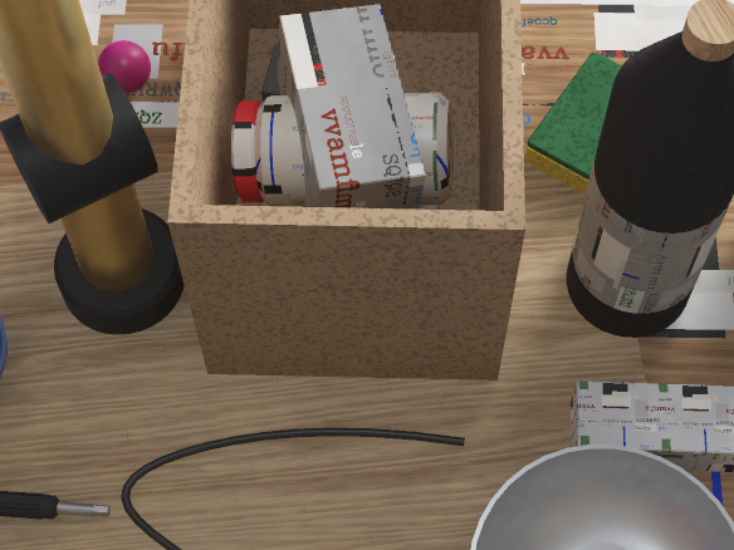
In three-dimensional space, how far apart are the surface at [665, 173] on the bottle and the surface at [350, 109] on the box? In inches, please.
7.8 in
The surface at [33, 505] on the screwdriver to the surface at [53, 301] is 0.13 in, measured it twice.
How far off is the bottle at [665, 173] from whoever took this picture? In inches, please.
33.6 in
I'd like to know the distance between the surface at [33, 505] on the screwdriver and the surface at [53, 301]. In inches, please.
It looks closer to 6.1 in, so I'd double-check that 0.13 in.
